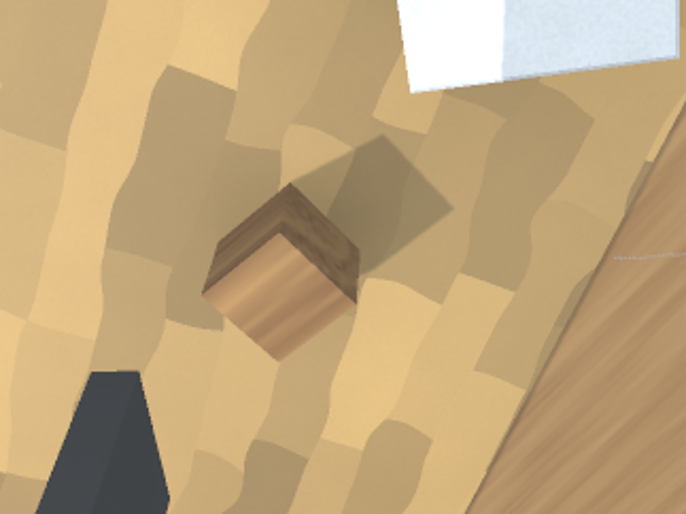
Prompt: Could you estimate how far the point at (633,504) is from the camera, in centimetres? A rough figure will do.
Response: 25 centimetres.

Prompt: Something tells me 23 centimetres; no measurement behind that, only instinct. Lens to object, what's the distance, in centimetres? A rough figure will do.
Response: 25 centimetres.

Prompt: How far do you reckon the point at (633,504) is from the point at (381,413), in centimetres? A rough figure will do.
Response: 7 centimetres.

